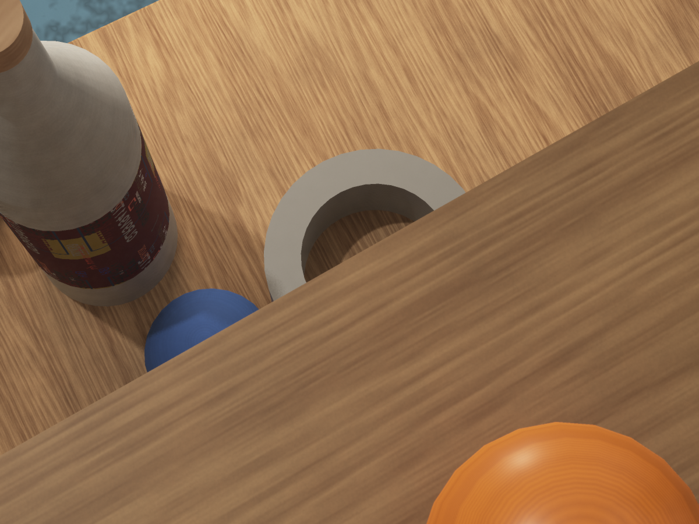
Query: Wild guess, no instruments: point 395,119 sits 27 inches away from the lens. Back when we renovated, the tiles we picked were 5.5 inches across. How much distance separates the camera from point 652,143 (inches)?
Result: 17.6 inches
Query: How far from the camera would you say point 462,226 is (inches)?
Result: 17.4 inches
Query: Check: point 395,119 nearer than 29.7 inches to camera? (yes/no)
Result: No
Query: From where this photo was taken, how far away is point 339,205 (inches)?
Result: 33.9 inches
